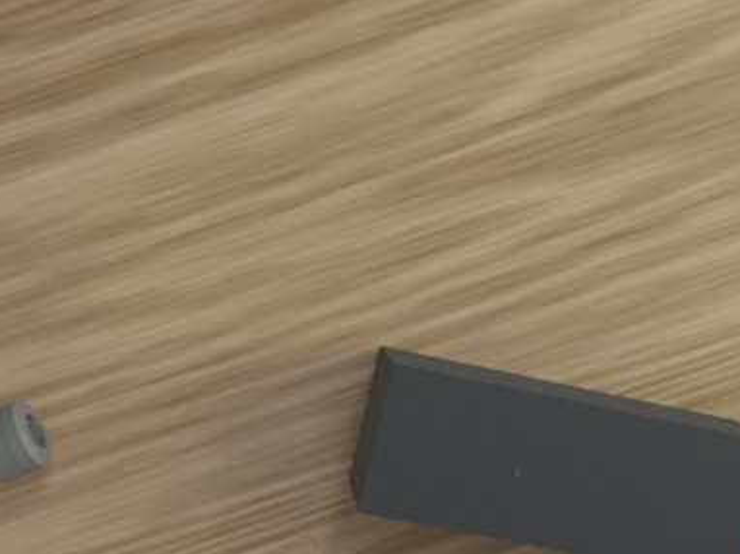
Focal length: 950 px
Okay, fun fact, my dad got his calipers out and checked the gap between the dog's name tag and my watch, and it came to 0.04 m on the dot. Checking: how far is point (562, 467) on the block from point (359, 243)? 0.064 m
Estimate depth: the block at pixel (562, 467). 0.196 m
